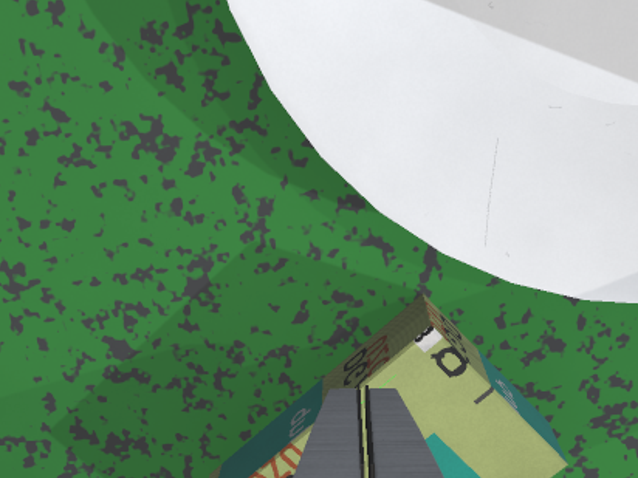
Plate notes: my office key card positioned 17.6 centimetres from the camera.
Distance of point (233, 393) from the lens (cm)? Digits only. 24.1
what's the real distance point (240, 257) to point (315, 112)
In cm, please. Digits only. 5.5
